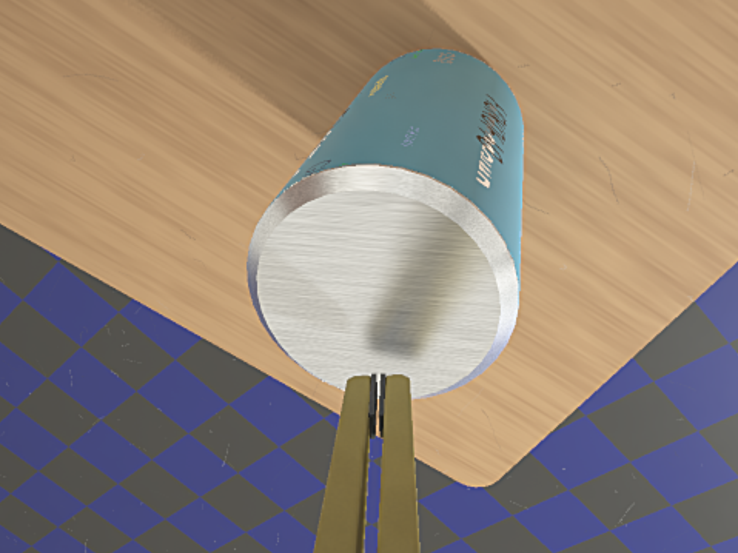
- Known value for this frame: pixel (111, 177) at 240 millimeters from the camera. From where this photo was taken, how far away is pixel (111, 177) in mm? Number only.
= 240
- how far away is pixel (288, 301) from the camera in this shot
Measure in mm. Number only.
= 128
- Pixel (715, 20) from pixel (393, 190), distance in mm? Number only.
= 122
